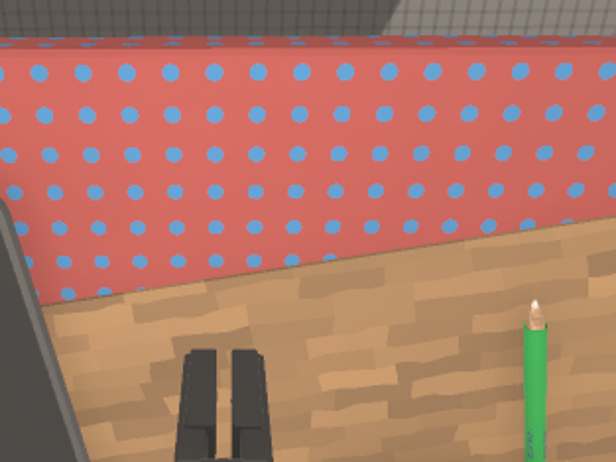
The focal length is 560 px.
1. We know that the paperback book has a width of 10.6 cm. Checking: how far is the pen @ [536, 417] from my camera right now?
Approx. 24.8 cm.
